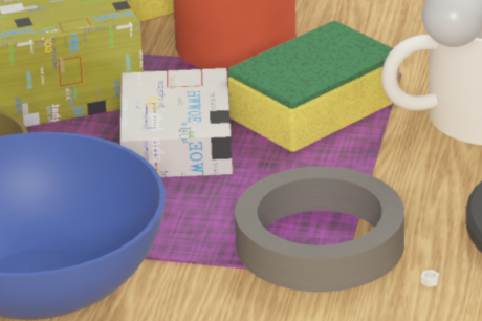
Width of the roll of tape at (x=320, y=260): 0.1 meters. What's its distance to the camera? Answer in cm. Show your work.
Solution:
Physical size ≈ 10.0 cm, as given
Opposite edges: (236, 229), (403, 229)
Apparent size = 403 - 236 = 167 px
Focal length ≈ 2280 px
Depth = focal length × physical size / apparent size = 2280 × 10.0 / 167 = 136.5 cm
